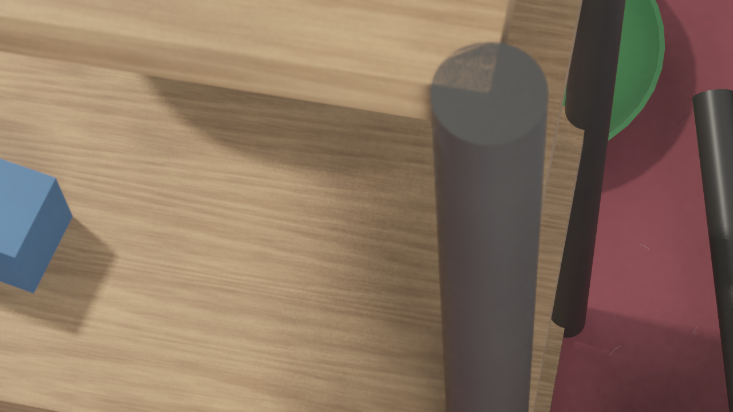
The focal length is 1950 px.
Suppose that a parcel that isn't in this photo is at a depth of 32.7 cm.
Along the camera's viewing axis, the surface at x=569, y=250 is 98.2 cm out.
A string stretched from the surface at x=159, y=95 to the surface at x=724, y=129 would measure 43.8 cm.
